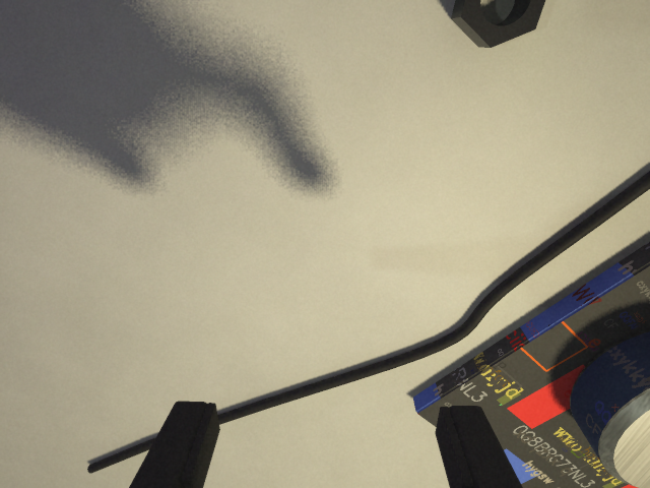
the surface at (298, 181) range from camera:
17.2 centimeters
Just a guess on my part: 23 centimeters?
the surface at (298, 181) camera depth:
17.2 centimeters
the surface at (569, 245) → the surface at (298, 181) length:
12.5 centimeters
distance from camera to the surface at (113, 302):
20.6 centimeters
